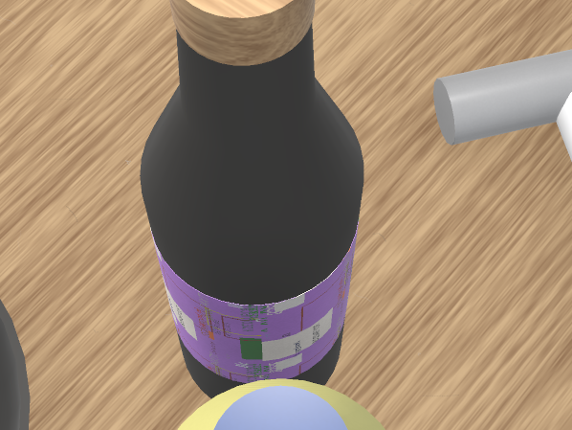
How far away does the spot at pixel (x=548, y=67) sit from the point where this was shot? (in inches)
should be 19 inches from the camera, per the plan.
about 18 inches
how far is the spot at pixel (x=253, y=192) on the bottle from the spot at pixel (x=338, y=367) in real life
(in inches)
about 6.6 inches
